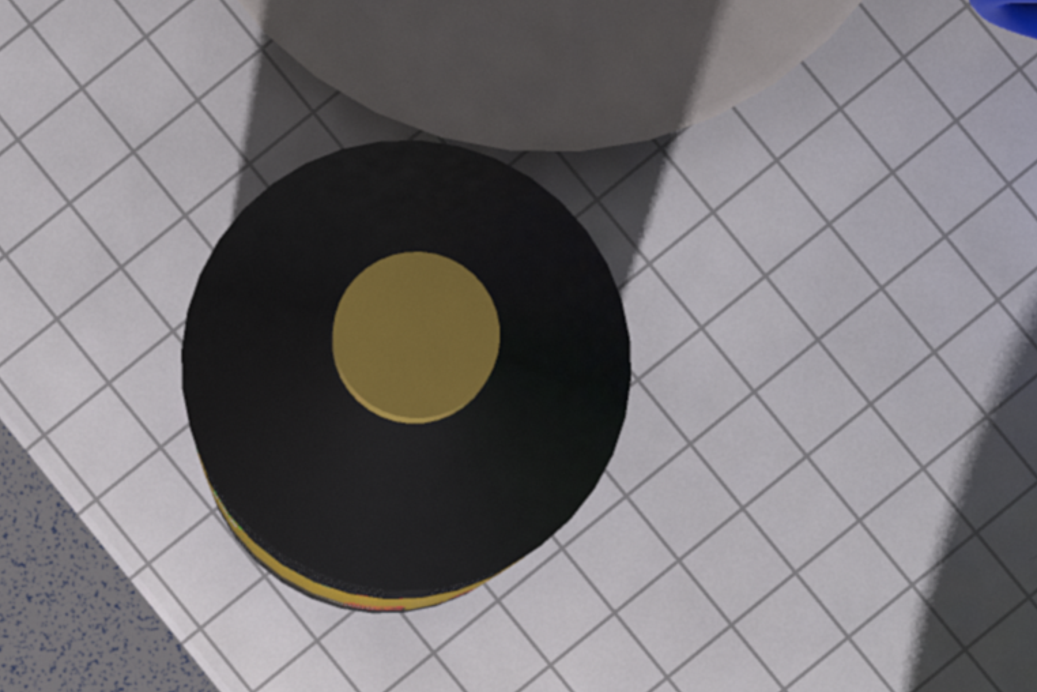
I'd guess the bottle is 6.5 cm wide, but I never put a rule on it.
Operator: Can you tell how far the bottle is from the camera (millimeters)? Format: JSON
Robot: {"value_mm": 942}
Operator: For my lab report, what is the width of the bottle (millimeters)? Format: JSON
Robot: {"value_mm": 87}
